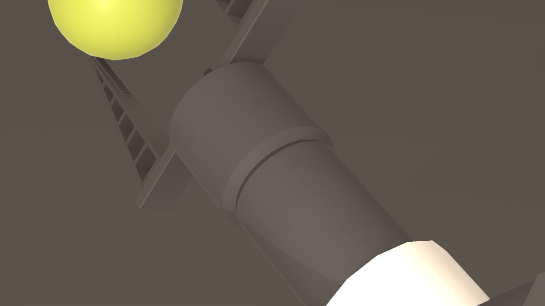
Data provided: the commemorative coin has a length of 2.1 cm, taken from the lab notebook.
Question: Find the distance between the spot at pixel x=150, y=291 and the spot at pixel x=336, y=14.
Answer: 83.6 cm

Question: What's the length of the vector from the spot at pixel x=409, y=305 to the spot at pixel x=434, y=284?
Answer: 1.5 cm

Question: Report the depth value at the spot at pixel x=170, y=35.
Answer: 250.4 cm

